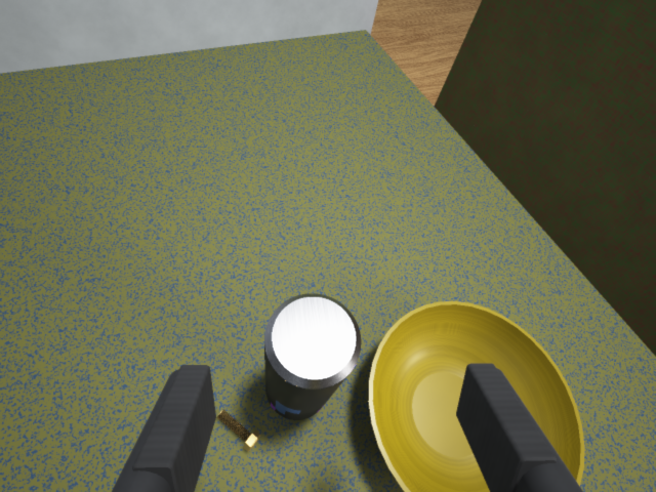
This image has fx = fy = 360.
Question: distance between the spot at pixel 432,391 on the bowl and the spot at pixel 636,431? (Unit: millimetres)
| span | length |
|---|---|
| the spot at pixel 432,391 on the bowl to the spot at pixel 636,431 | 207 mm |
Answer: 207 mm

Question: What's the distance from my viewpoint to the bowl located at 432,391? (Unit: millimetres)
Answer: 343 mm

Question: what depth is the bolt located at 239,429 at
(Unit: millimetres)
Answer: 298 mm

